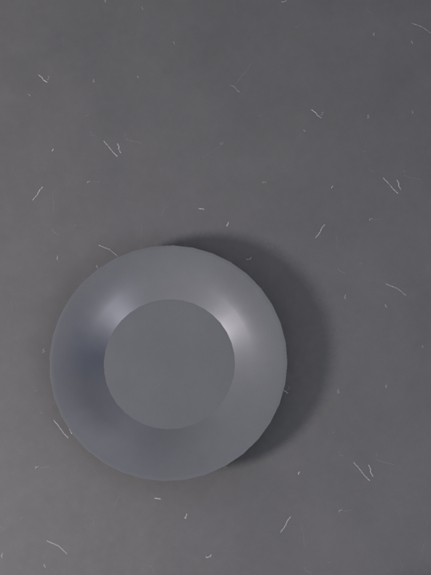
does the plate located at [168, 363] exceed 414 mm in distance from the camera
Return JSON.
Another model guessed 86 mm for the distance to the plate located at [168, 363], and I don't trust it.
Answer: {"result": true}
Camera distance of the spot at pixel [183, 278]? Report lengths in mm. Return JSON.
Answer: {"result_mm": 669}
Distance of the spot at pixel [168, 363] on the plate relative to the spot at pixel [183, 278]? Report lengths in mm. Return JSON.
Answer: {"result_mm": 63}
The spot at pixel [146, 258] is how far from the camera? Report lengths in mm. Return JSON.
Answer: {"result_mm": 666}
